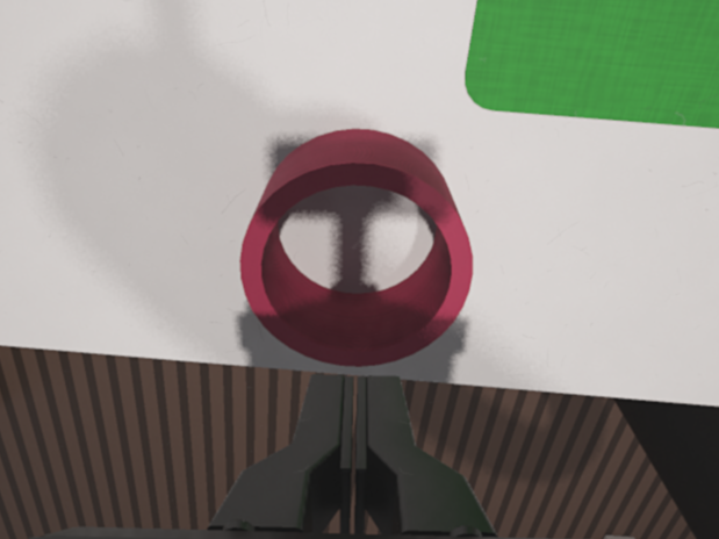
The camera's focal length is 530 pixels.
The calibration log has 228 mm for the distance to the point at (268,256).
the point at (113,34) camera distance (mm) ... 212
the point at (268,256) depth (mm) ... 228
